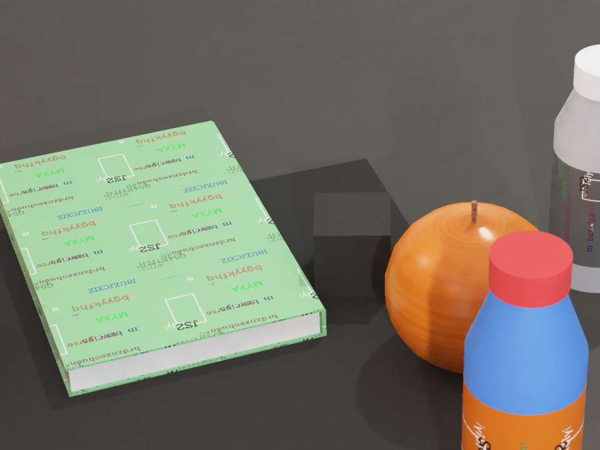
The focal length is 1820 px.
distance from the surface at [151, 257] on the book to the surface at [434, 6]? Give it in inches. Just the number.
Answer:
12.6
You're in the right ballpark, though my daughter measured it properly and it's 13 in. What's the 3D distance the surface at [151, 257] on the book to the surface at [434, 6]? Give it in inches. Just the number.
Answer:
13
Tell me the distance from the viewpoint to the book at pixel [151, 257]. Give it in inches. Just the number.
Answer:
35.6
